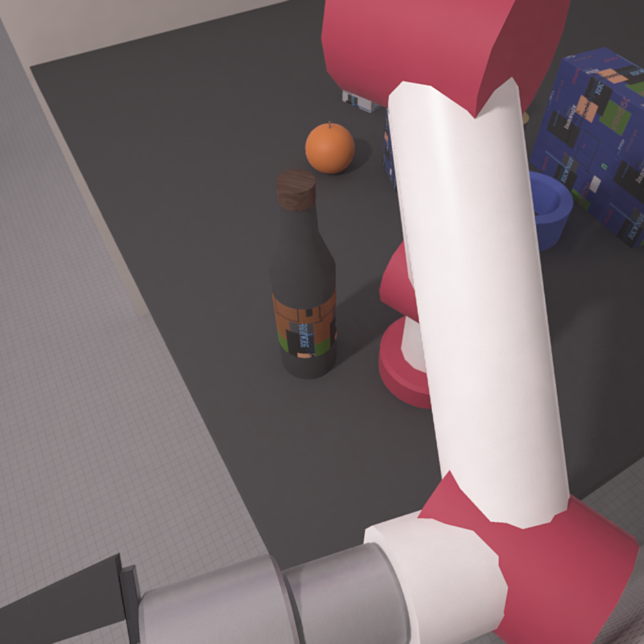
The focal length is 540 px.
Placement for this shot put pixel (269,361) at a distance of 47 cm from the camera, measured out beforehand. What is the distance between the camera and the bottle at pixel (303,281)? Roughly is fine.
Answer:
The depth is 37 cm.
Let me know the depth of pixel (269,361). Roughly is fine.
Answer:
47 cm, as you mentioned.
